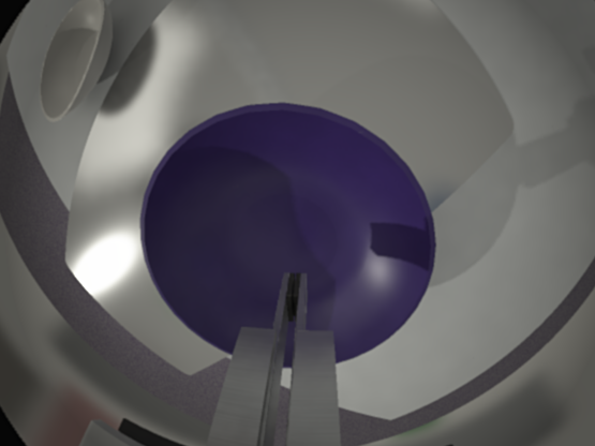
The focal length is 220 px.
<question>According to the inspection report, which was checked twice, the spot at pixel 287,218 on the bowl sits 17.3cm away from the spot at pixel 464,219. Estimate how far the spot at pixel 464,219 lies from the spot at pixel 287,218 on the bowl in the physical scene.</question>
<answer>17.3cm</answer>
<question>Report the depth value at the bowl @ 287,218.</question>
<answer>roughly 18.7cm</answer>
